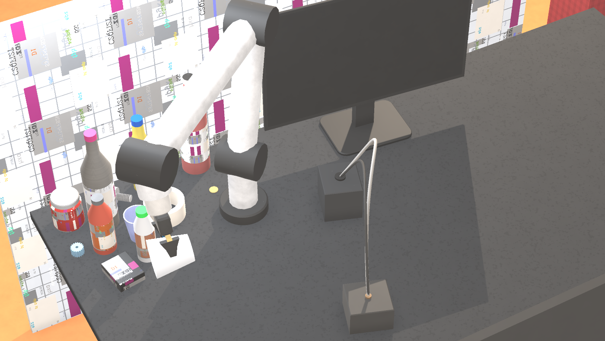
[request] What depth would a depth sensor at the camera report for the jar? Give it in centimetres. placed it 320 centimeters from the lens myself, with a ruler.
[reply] 320 centimeters
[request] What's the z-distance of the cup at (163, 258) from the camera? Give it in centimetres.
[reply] 281 centimeters
